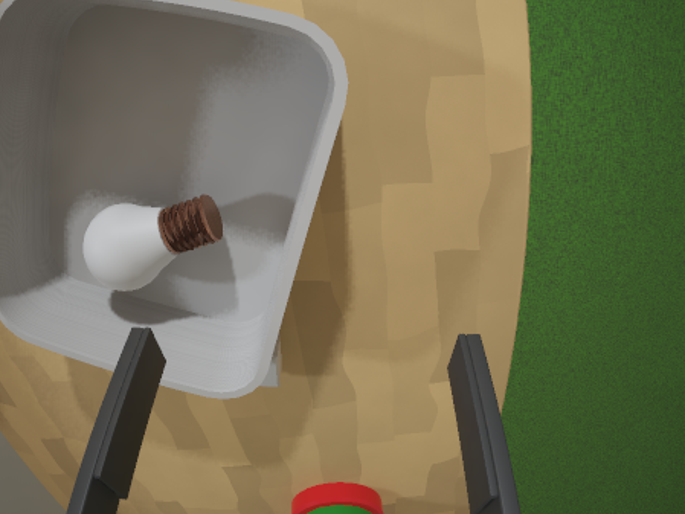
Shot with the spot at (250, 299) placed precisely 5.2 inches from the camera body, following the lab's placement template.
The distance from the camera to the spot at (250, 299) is 5.2 inches.
